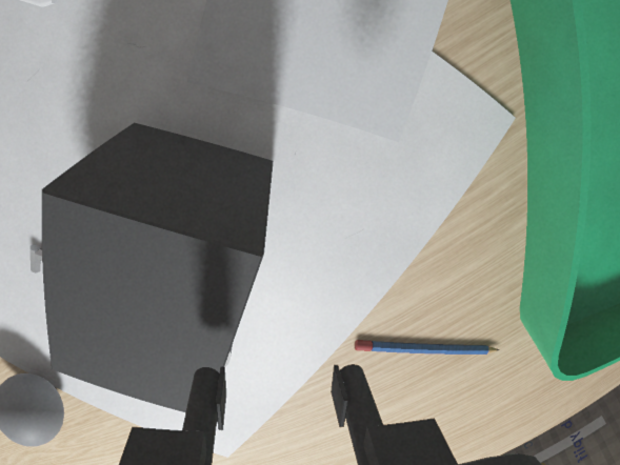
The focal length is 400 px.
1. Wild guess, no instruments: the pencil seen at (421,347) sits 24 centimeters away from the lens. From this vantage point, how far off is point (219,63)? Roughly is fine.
17 centimeters
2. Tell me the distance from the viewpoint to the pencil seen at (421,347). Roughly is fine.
27 centimeters
